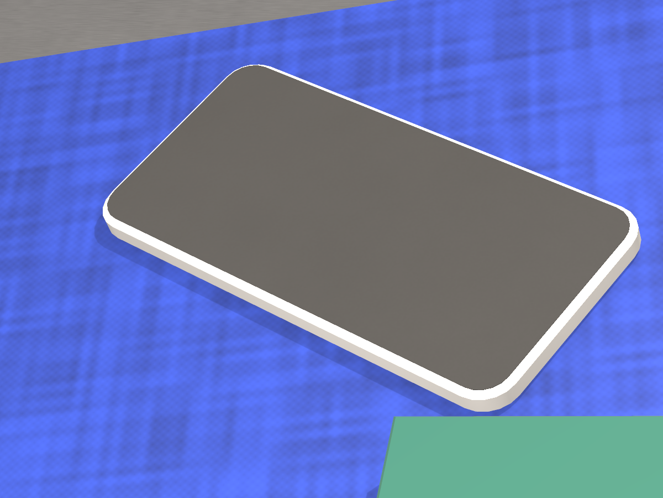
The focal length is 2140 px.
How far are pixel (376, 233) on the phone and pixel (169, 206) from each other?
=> Approx. 7 cm
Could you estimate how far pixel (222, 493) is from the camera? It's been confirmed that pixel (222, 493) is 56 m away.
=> That 56 m doesn't fit this picture. I'd estimate 56 cm.
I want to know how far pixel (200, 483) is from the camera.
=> Approx. 56 cm
